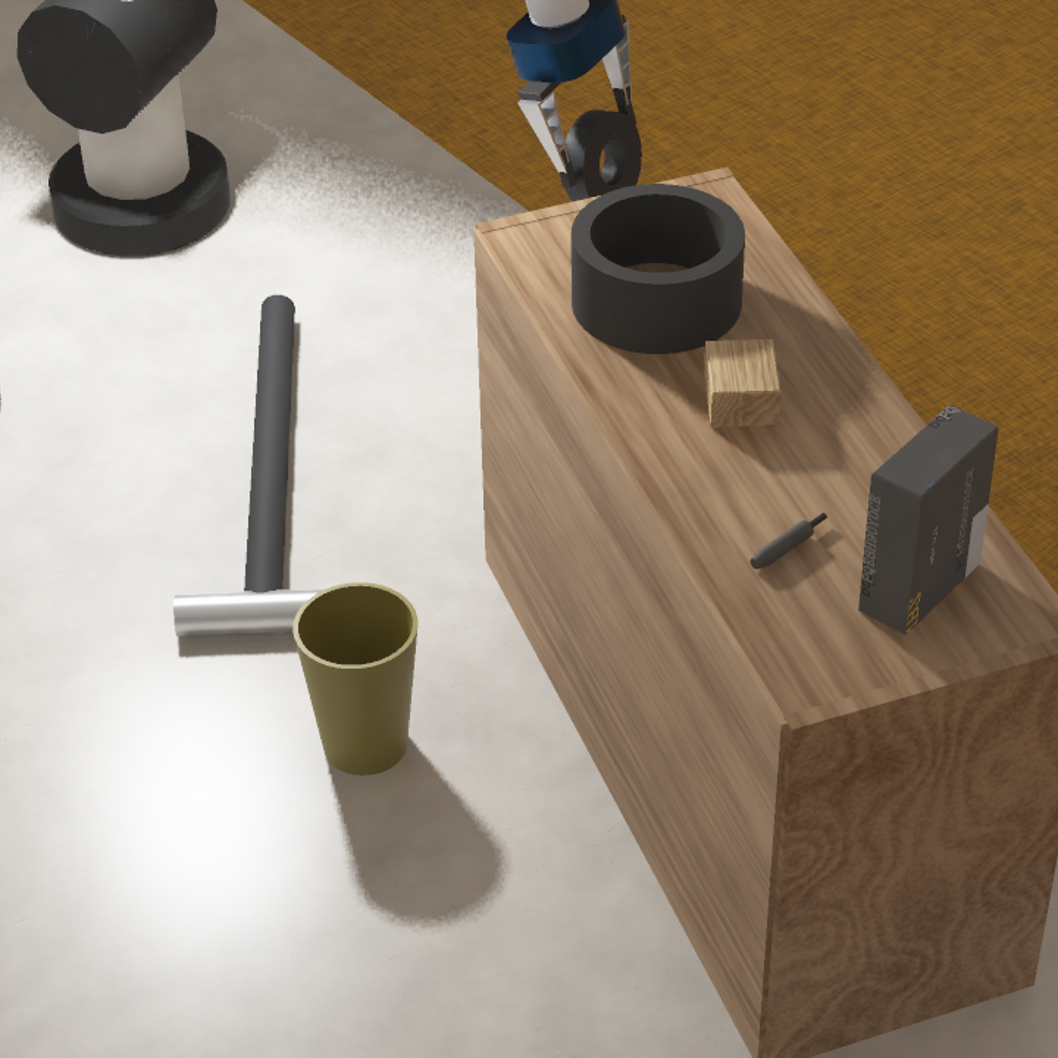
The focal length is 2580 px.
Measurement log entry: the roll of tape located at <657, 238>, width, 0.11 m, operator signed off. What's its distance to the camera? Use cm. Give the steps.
Actual size ~ 11.0 cm (your figure)
Edge pixels: (572, 268), (742, 268)
Apparent size = 742 - 572 = 170 px
Depth = focal length * actual size / apparent size = 2580 * 11.0 / 170 = 166.9 cm
